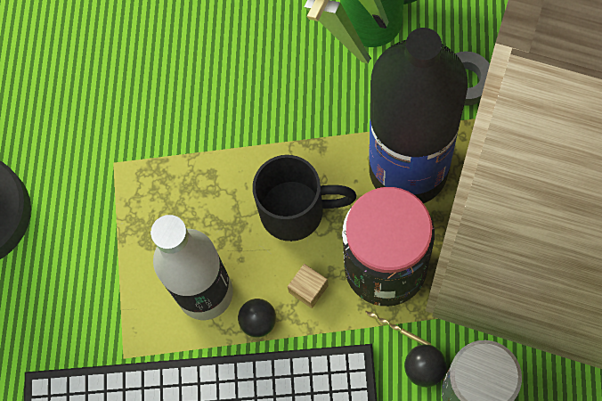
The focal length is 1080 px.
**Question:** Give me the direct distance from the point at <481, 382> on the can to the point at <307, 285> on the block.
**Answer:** around 0.22 m

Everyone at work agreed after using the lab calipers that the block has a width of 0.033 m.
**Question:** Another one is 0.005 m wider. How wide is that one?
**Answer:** 0.038 m

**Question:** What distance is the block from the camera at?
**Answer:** around 1.135 m

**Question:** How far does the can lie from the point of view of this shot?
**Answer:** around 1.004 m

